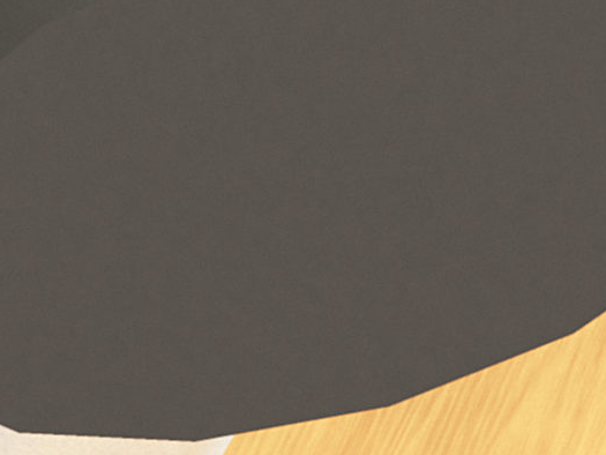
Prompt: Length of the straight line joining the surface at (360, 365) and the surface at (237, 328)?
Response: Approx. 0.017 metres.

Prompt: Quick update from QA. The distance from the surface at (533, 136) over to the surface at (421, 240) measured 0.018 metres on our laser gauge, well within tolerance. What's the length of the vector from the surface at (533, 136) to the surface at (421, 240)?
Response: 0.018 metres.

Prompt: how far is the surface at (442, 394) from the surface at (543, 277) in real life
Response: Approx. 0.607 metres.

